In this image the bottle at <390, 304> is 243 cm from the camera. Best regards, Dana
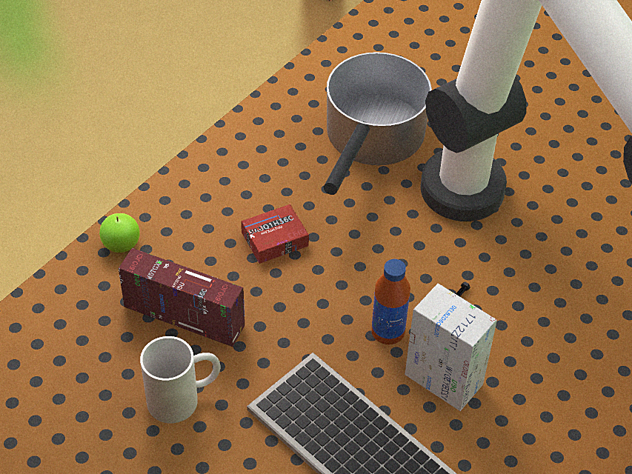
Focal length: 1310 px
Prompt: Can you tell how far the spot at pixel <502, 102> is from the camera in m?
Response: 2.52 meters.

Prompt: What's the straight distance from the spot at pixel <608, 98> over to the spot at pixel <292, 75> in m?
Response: 1.02 meters.

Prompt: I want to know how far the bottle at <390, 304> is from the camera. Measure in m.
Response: 2.43 meters.

